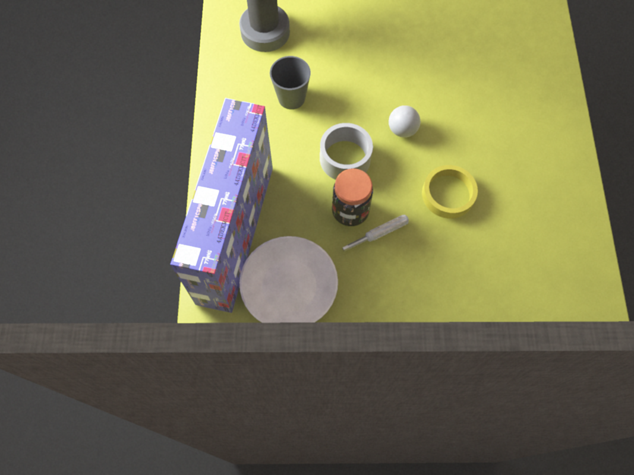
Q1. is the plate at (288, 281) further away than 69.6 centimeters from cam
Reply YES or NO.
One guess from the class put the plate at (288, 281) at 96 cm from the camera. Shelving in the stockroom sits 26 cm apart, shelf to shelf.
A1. YES

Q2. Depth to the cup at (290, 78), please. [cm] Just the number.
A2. 118

